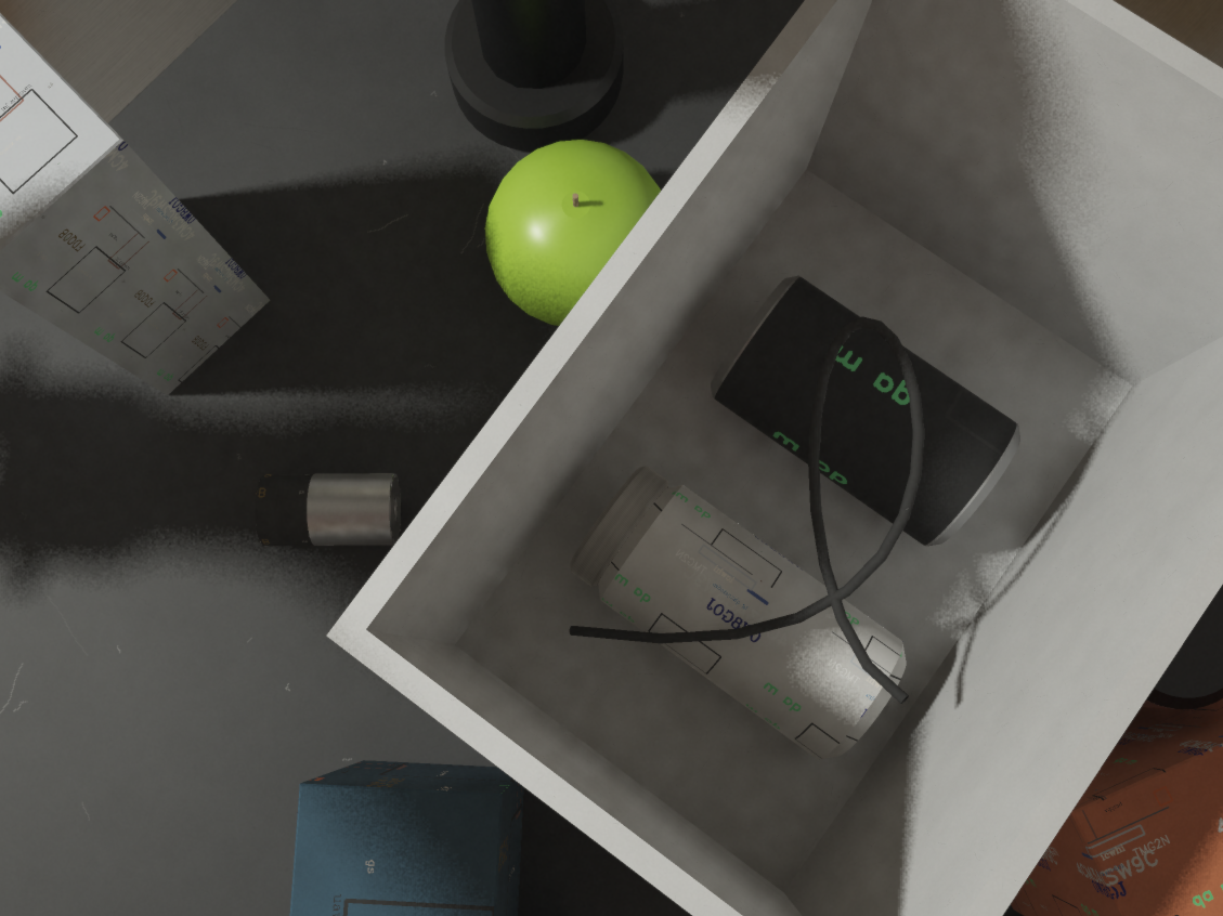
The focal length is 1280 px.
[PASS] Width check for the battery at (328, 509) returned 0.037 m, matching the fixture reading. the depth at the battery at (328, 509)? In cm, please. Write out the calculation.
Actual size ≈ 3.7 cm (given)
Opposite edges: (327, 474), (327, 545)
Apparent size = 545 - 474 = 71 px
Distance = focal length * actual size / apparent size = 1280 * 3.7 / 71 = 66.7 cm
